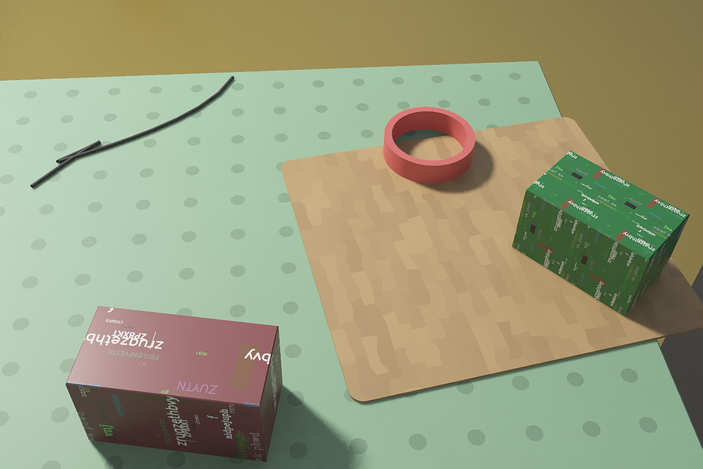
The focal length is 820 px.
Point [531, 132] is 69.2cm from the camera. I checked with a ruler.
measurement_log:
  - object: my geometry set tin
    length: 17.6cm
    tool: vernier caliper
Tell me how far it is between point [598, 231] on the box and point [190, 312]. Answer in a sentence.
Measured point to point, point [598, 231] on the box and point [190, 312] are 27.6cm apart.
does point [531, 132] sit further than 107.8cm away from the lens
No
